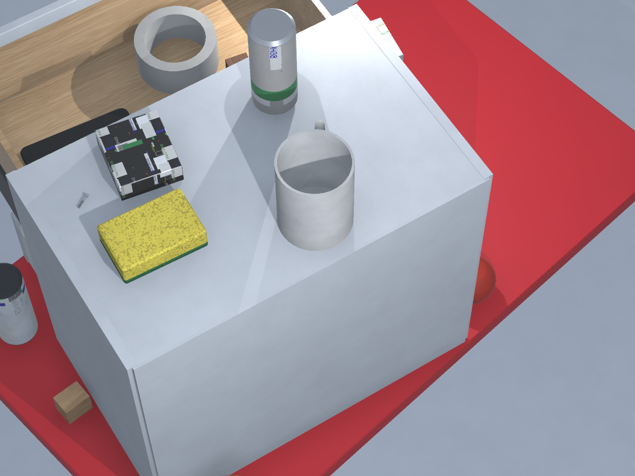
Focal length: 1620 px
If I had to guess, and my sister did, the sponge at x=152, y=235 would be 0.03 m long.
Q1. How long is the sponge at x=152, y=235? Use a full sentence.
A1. Along its longest axis, the sponge at x=152, y=235 measures 0.1 m.

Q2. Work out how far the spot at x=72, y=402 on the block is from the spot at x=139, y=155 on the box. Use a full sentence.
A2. Measured in 3D, the distance from the spot at x=72, y=402 on the block to the spot at x=139, y=155 on the box is 0.42 m.

